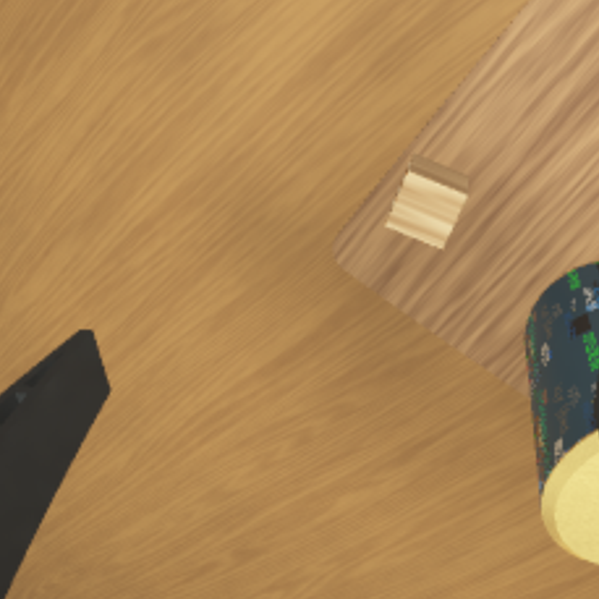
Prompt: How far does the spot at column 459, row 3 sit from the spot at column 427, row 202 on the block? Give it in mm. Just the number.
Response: 77

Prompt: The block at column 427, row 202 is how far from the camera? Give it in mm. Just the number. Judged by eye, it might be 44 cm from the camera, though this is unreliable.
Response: 242

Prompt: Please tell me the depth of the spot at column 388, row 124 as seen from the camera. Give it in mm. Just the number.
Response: 256

